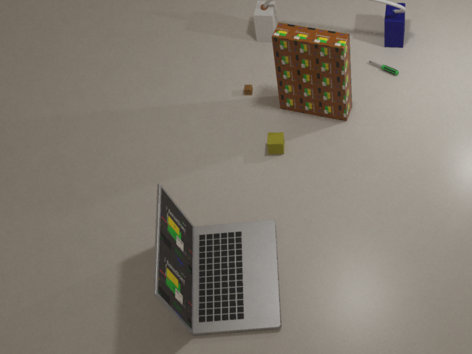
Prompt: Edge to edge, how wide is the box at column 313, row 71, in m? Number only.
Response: 0.21

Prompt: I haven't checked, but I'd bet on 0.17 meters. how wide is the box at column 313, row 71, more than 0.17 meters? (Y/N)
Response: Y

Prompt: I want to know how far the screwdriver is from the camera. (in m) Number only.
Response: 2.89

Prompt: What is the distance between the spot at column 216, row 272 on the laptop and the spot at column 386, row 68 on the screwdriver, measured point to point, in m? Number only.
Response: 0.83

